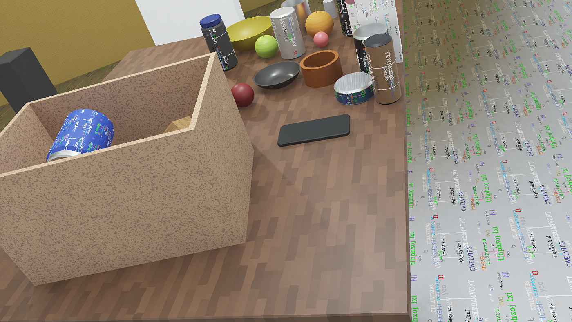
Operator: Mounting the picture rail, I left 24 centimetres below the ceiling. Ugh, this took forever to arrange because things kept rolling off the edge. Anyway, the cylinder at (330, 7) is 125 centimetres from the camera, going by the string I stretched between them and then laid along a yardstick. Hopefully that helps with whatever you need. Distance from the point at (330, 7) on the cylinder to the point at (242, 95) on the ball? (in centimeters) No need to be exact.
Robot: 42 centimetres.
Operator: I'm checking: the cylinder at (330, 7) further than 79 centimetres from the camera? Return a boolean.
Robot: True
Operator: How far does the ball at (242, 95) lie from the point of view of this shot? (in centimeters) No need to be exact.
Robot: 98 centimetres.
